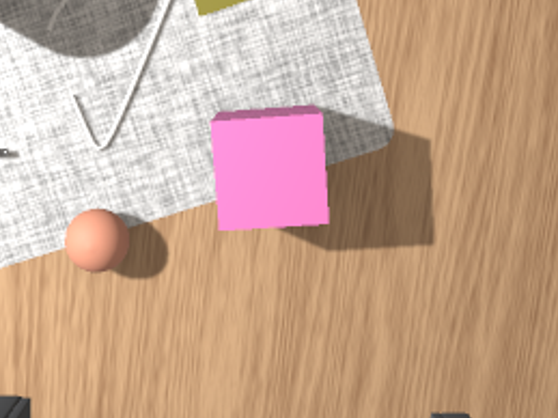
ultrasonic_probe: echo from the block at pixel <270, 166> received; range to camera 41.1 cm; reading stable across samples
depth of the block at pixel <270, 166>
No need to estimate: it's 41.1 cm.
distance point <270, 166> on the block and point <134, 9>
I get 13.9 cm.
